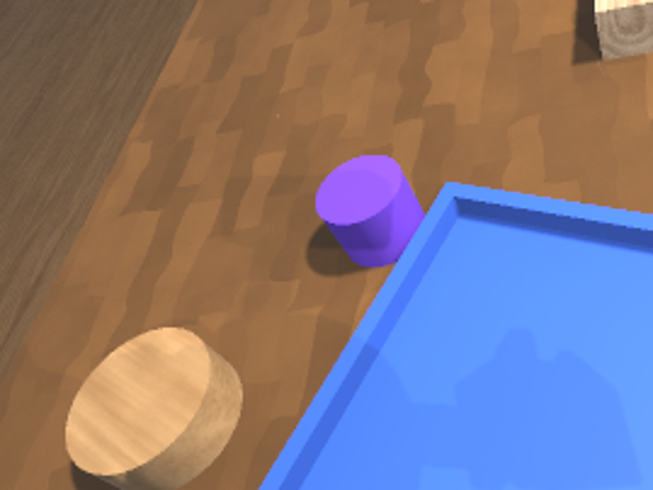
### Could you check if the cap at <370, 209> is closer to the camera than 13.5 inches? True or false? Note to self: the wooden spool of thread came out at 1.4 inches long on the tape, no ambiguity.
True

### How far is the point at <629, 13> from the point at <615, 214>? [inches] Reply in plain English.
The distance is about 4.5 inches.

